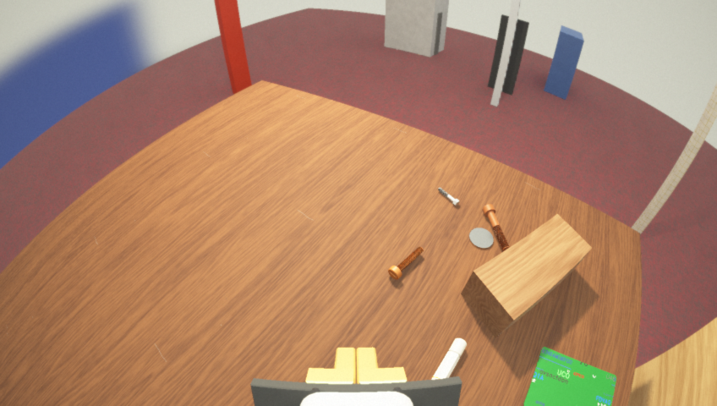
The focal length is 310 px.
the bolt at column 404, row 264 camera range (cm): 25
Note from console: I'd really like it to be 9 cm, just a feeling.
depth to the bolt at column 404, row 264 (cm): 25
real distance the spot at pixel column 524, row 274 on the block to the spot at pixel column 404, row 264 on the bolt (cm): 10
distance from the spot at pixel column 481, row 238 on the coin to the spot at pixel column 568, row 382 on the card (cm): 16
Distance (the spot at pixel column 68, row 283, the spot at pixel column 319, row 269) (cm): 30
